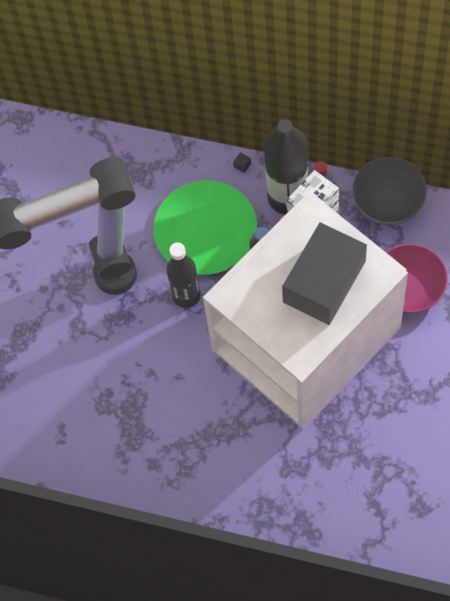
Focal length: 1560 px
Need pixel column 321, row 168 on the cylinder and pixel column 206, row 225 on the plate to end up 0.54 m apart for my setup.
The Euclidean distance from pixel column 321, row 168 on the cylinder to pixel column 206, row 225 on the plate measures 0.27 m.
